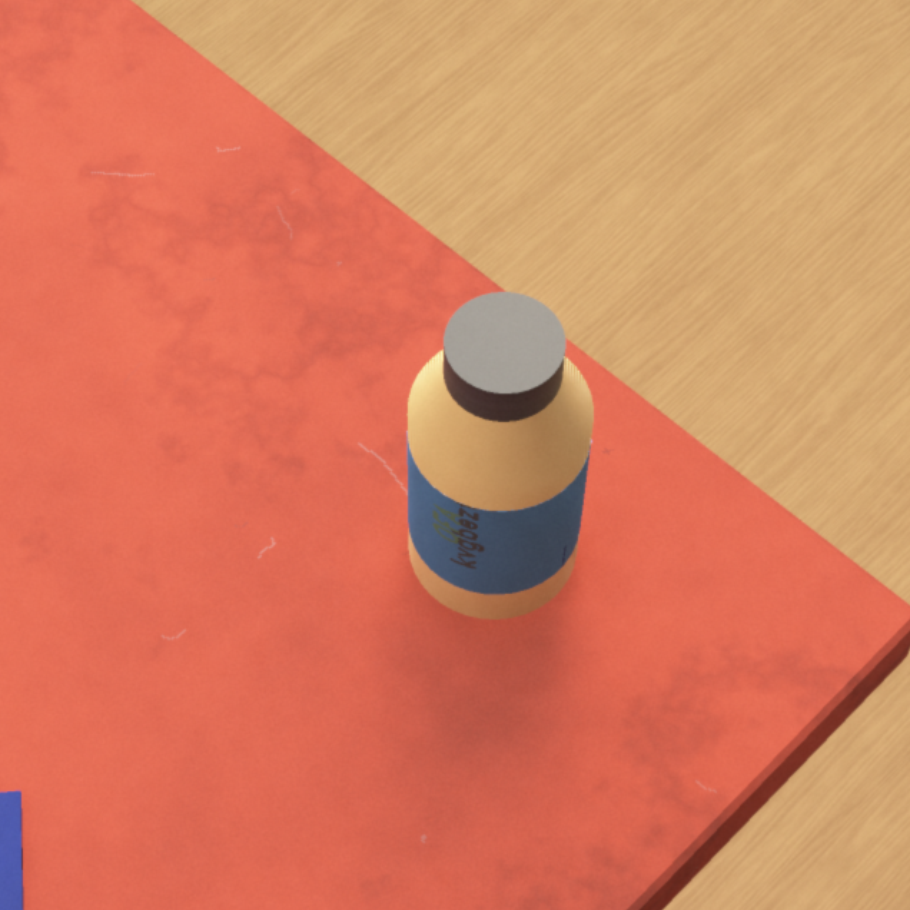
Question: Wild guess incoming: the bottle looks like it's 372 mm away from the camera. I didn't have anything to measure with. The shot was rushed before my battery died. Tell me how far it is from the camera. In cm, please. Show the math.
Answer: Physical size ≈ 4.6 cm
Edges: (408, 455), (588, 455)
Size in the image = 588 − 408 = 180 px
Focal length ≈ 2270 px
Distance from the camera = focal length × physical size ÷ size in the image = 2270 × 4.6 ÷ 180 = 58.0 cm
